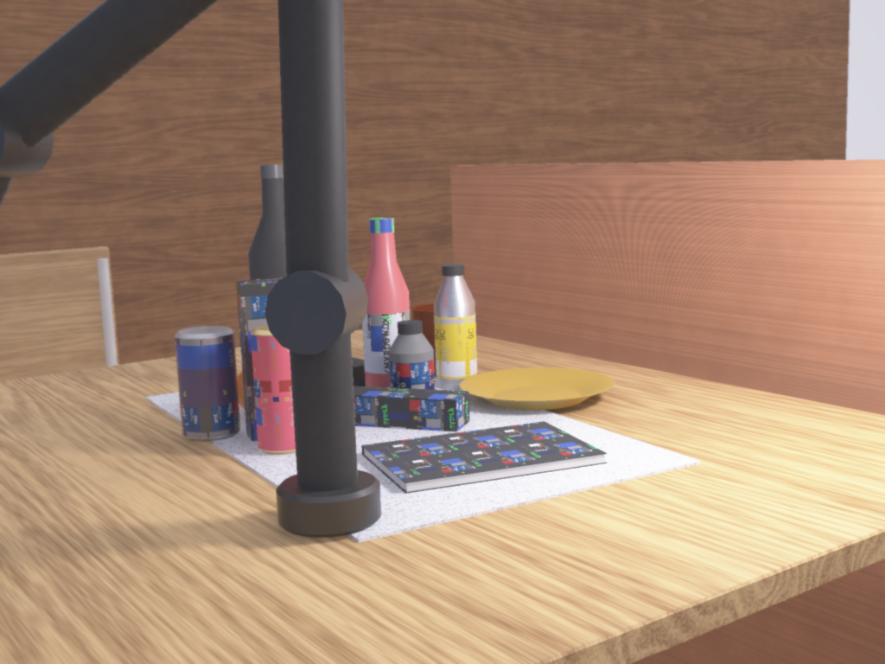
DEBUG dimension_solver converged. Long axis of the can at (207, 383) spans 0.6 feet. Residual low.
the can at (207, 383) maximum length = 0.6 feet
